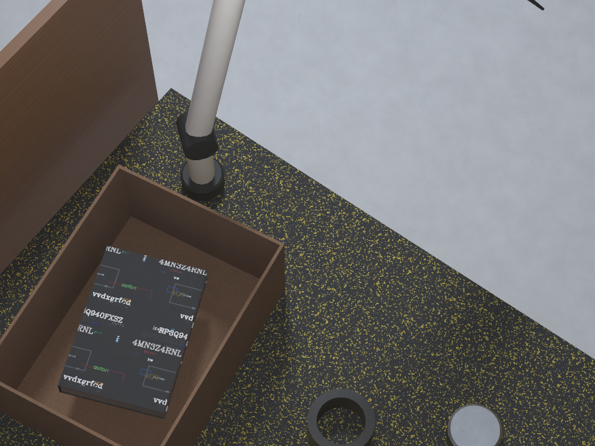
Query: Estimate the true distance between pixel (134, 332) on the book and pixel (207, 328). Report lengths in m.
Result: around 0.15 metres
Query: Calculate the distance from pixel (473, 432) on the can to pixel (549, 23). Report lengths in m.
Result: around 1.46 metres
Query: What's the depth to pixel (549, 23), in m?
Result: around 3.3 metres
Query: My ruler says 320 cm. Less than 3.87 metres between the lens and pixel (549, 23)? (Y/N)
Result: Y
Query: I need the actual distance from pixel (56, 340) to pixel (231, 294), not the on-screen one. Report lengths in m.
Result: around 0.29 metres
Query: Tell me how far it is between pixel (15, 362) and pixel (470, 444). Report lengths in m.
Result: around 0.7 metres
